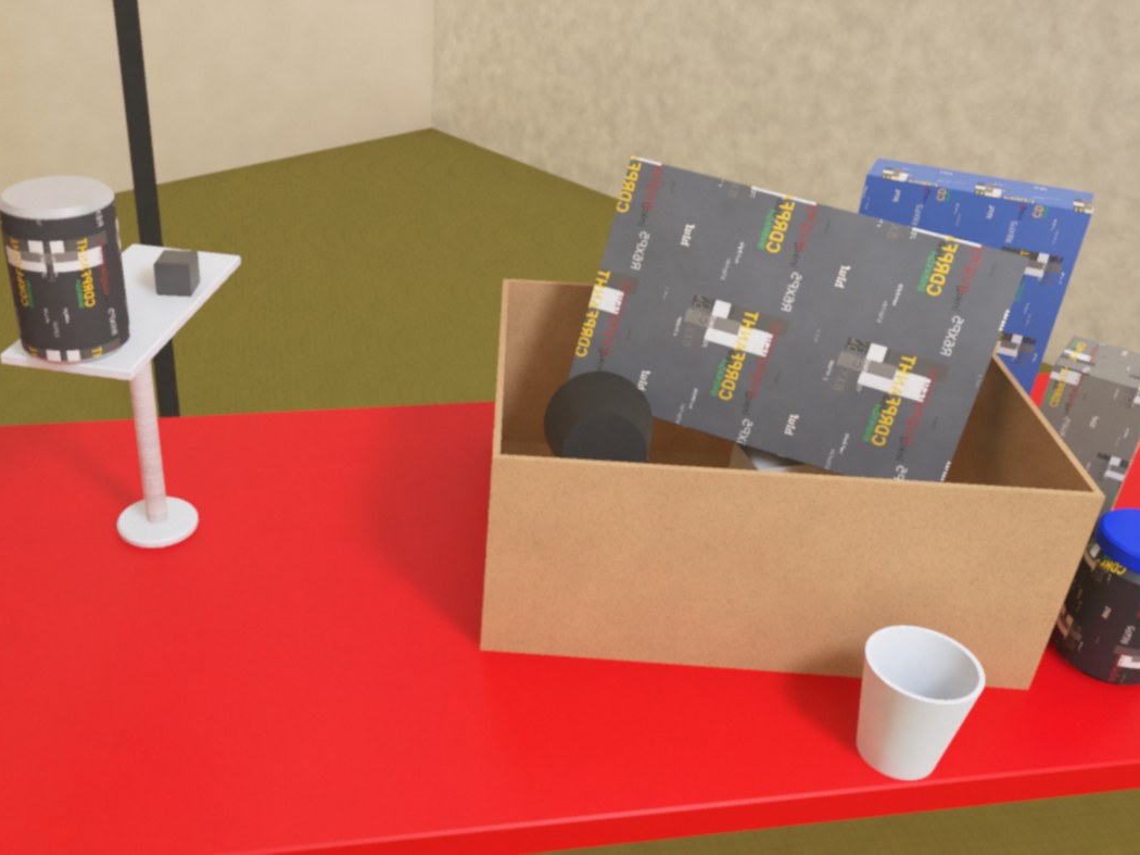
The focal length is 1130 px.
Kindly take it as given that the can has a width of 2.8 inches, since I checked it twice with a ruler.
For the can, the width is 2.8 inches.
